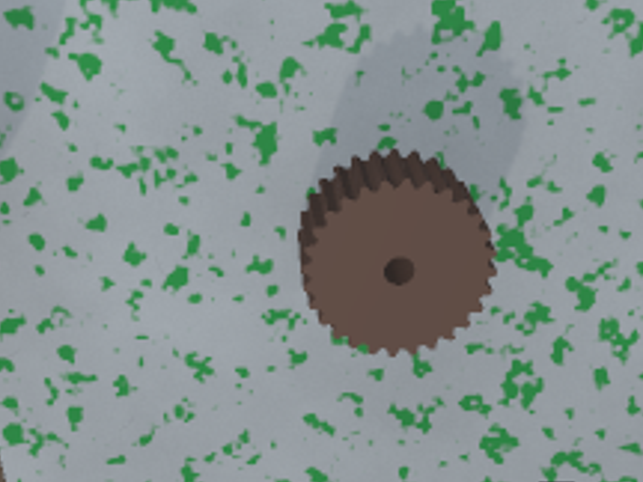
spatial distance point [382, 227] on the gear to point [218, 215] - 4.2 centimetres
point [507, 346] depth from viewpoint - 27.5 centimetres
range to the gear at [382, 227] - 23.7 centimetres
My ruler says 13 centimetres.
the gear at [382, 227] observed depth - 13 centimetres
